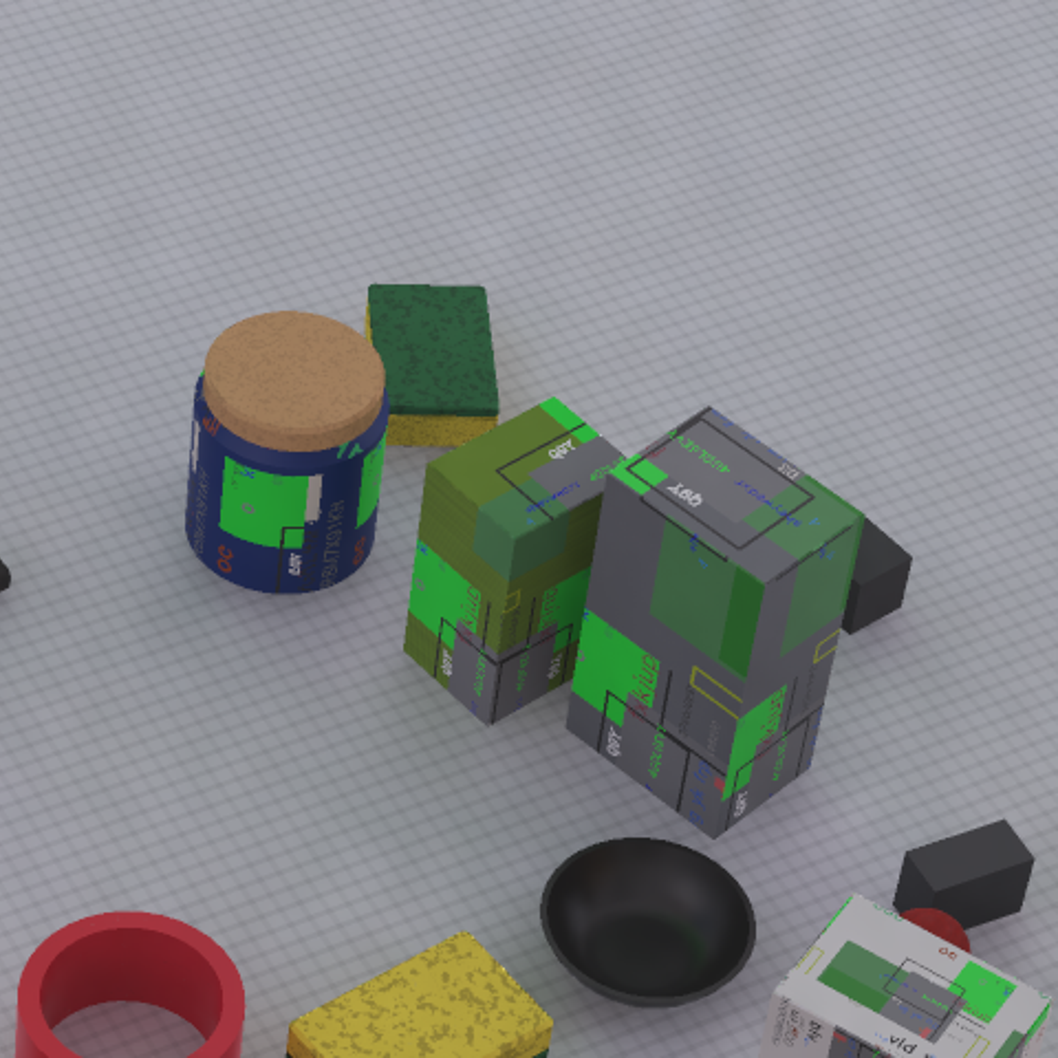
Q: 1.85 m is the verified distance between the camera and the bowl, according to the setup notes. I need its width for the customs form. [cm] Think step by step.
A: Distance from the camera = 185.0 cm (your figure)
Edges: (541, 923), (754, 923)
Size in the image = 754 - 541 = 213 px
Focal length ~ 4660 px
Real size = distance from the camera * size in the image / focal length = 185.0 * 213 / 4660 = 8.5 cm
